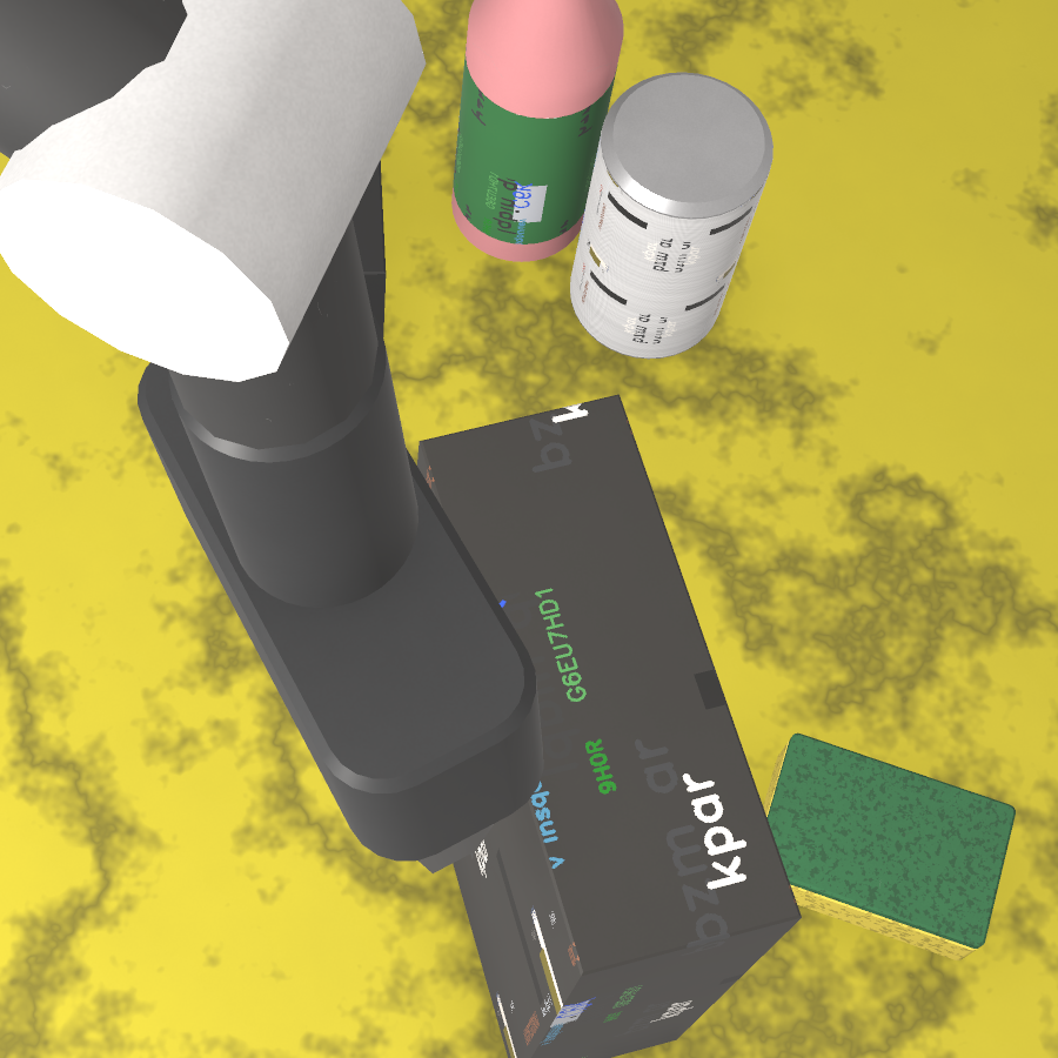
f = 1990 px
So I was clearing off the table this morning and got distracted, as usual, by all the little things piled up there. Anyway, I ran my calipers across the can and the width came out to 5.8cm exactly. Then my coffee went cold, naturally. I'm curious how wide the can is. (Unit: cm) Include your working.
Real size = 5.8 cm (given)
There's nothing to calculate: the width is 5.8 cm.
